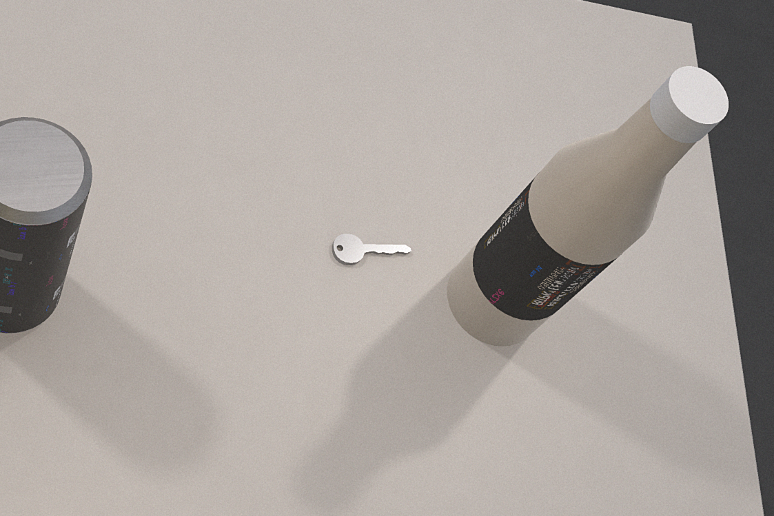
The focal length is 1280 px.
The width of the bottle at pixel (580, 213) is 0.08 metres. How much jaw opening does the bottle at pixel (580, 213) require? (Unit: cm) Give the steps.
Physical size: about 8.0 cm, as given
Answer: 8.0 cm
